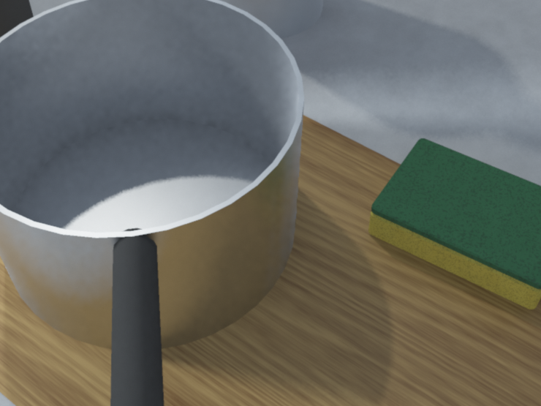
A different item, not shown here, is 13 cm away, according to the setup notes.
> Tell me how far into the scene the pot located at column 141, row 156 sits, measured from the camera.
58.7 cm
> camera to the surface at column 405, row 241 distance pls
53 cm
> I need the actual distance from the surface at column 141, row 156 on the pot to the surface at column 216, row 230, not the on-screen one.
18.2 cm
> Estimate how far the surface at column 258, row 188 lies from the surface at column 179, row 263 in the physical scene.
5.7 cm
